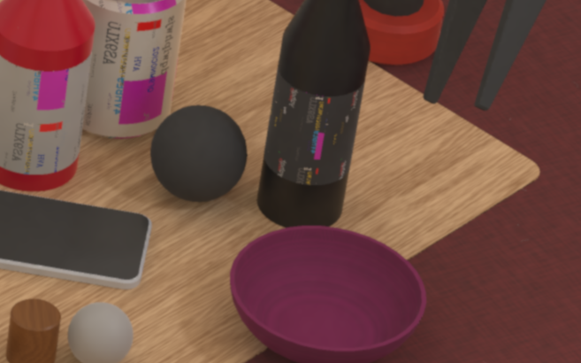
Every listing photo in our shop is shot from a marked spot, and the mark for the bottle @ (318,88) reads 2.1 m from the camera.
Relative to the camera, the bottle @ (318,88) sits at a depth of 2.1 m.
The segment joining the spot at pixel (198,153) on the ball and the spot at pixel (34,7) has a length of 0.1 m.
